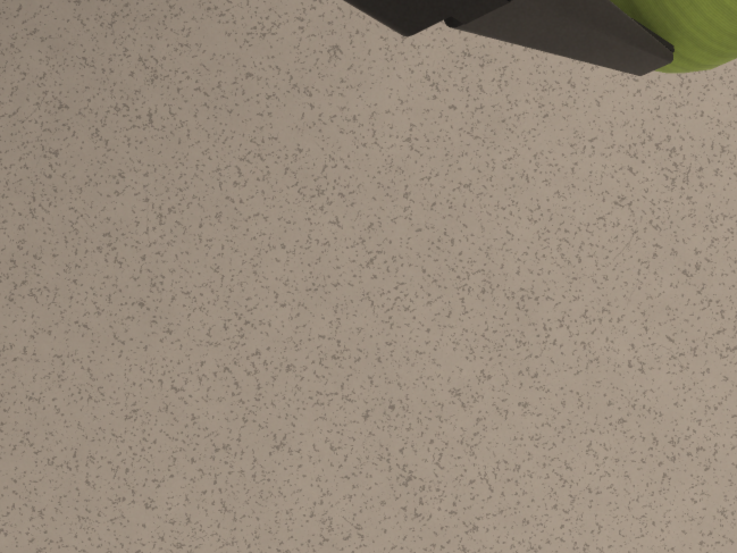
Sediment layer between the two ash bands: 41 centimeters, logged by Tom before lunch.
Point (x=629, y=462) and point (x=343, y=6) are 34.8 centimeters apart.
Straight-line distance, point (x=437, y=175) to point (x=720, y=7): 86.4 centimeters.
